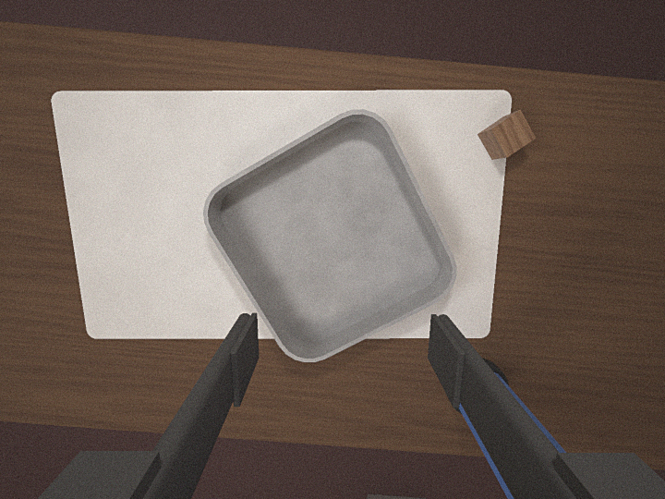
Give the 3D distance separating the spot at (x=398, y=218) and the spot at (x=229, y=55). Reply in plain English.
They're about 304 mm apart.

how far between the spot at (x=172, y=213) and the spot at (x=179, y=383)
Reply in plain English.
Roughly 262 mm.

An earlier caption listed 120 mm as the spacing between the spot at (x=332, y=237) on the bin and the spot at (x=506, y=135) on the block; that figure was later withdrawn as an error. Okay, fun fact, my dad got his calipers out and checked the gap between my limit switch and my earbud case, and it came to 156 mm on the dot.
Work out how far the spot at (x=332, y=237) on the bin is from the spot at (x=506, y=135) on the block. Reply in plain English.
~251 mm

